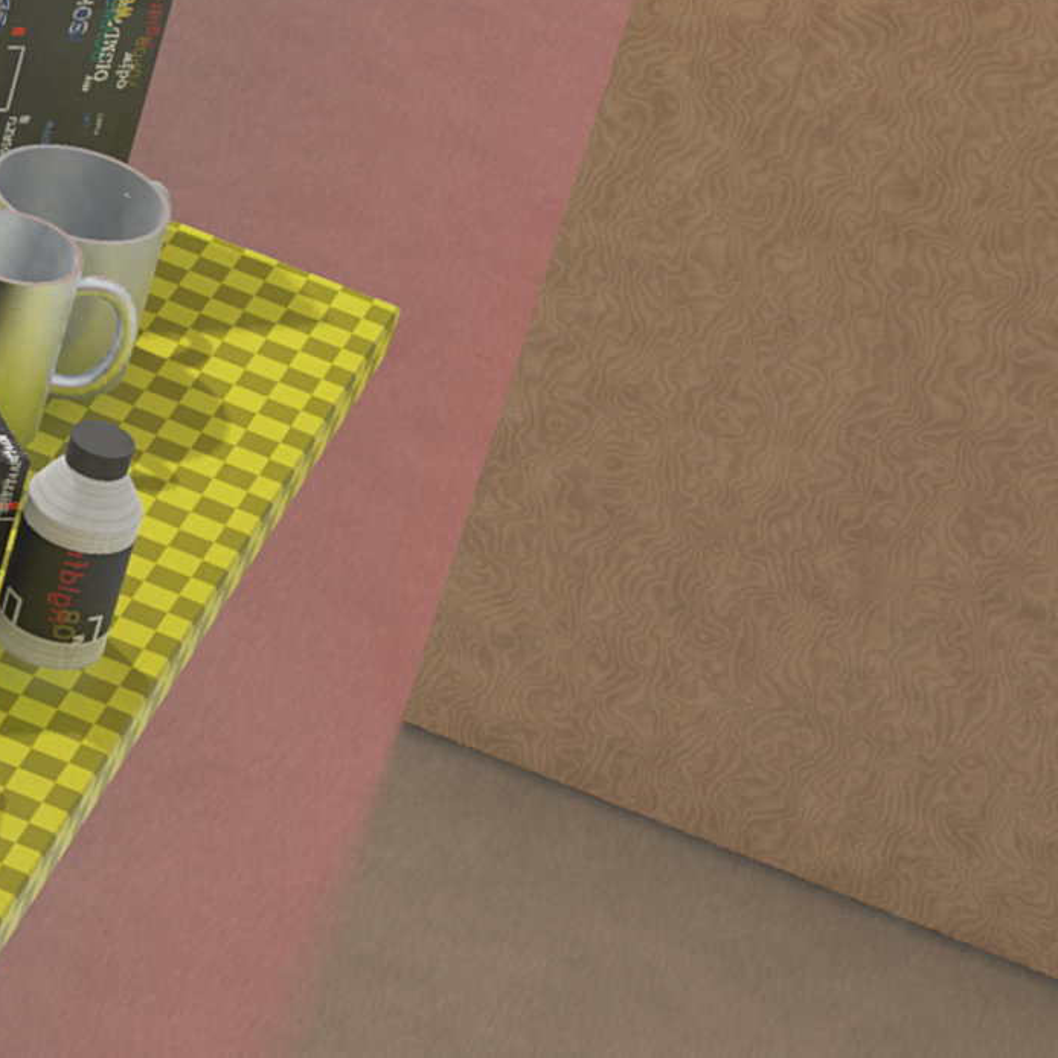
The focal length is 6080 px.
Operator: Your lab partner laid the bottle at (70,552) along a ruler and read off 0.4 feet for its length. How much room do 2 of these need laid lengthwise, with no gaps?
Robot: Going by the figure you gave, it's 0.8 feet.
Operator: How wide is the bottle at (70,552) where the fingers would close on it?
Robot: 0.2 feet
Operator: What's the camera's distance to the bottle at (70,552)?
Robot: The depth is 9.3 feet.
